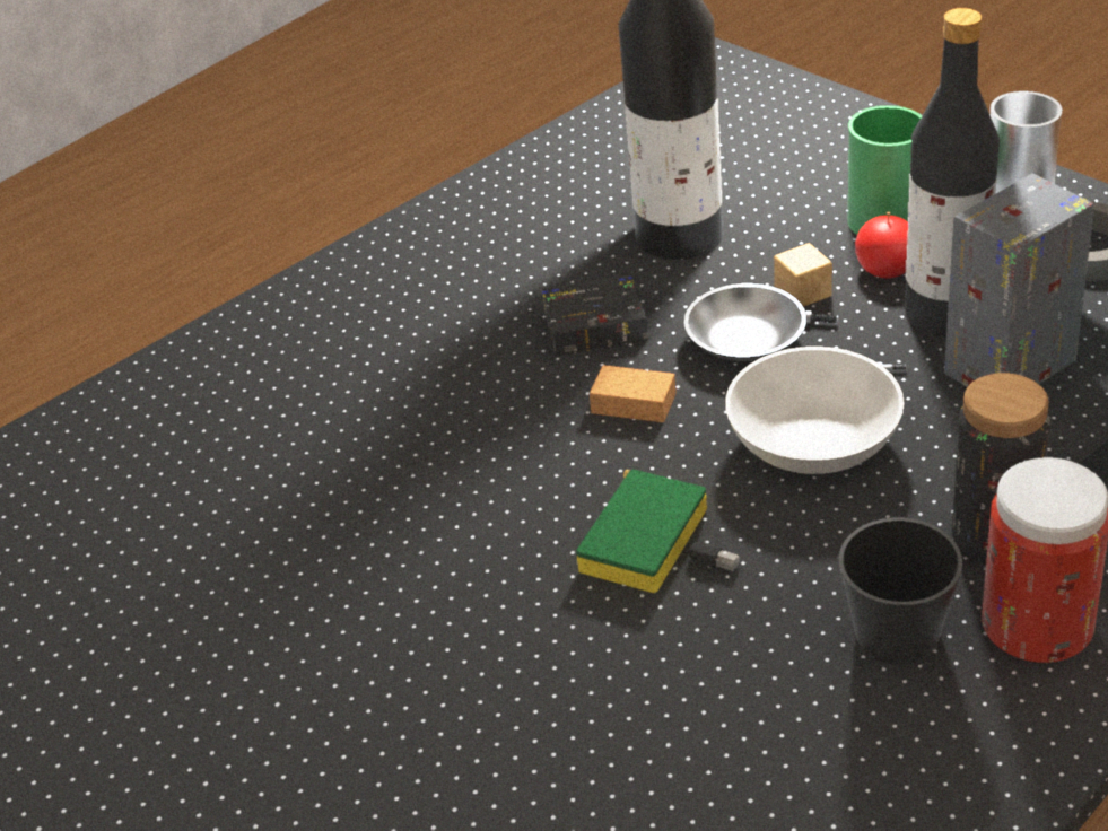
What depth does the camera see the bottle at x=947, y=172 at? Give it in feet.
Around 4.7 feet

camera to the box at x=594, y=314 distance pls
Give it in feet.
Around 5 feet

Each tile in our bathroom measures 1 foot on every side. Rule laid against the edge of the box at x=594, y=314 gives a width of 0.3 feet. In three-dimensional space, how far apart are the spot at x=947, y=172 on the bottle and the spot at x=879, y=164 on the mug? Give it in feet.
Around 0.6 feet

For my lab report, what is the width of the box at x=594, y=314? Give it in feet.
0.3 feet

